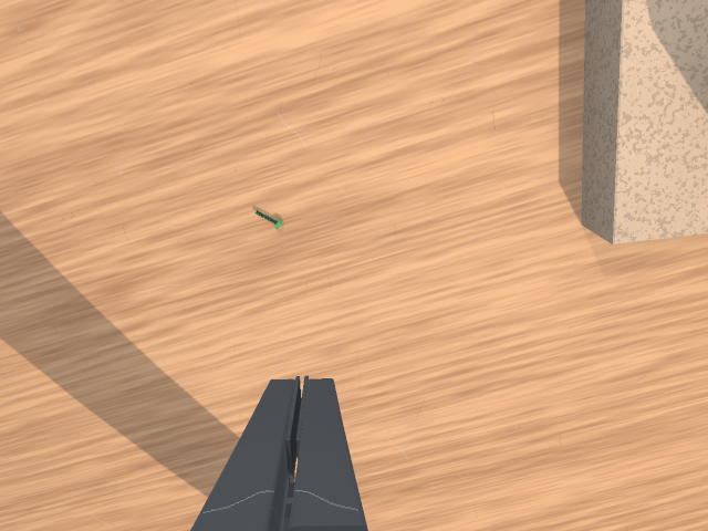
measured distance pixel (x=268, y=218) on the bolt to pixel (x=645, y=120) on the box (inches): 9
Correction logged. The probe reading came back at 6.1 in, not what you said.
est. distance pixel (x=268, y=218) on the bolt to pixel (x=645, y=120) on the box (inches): 6.1
